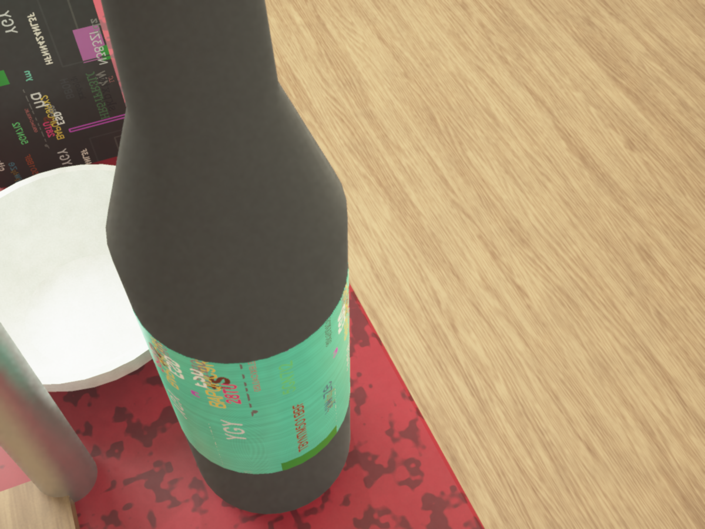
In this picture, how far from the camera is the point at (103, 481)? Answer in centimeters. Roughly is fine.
I'd say 31 centimetres.
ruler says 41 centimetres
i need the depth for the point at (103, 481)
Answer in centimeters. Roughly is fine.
41 centimetres, going by the figure you gave.
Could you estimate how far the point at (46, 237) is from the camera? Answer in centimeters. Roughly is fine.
That's 48 centimetres.
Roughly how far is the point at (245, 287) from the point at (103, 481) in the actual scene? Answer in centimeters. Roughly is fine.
I get 21 centimetres.
